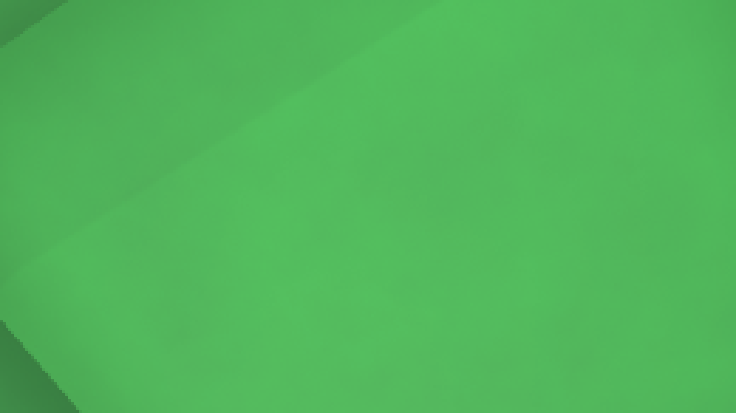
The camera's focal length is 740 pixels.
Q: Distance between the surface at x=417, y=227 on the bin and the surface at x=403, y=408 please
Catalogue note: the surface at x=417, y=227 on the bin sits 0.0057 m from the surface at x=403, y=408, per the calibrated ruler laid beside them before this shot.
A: About 0.077 m, going by the photo. Is 0.0057 m a typo?
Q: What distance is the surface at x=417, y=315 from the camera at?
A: 0.283 m
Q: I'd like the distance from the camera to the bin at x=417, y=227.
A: 0.274 m
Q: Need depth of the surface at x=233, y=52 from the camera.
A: 0.265 m
